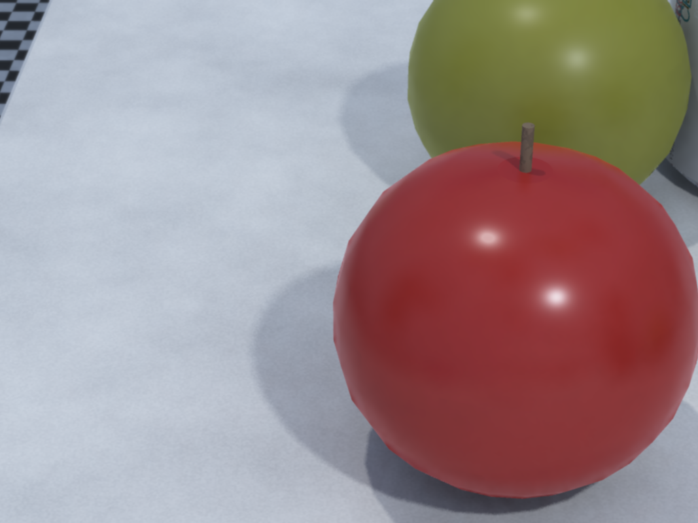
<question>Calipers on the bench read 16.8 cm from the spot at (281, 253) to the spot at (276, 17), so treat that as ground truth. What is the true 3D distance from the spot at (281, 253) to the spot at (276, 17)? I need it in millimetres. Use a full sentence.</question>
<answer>The direct distance between the spot at (281, 253) and the spot at (276, 17) works out to 168 mm.</answer>
